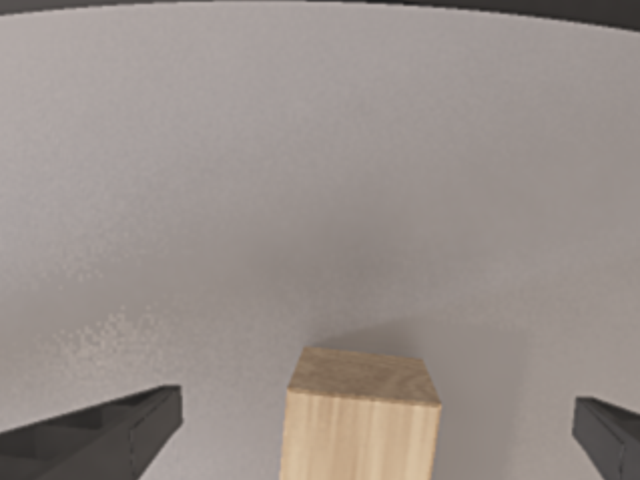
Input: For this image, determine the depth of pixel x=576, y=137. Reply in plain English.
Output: Looks like 26.9 centimetres.
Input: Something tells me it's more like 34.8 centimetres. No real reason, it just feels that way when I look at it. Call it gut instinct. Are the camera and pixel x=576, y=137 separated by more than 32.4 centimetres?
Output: No.
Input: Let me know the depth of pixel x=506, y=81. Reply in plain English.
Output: The camera is 27 centimetres from pixel x=506, y=81.
